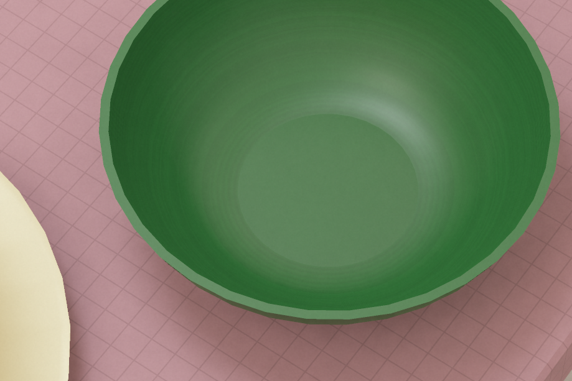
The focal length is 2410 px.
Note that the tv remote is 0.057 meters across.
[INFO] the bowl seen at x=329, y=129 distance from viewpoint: 0.799 meters.
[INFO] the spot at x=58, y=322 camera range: 0.747 meters.
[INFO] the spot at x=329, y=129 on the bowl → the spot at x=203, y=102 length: 0.043 meters.
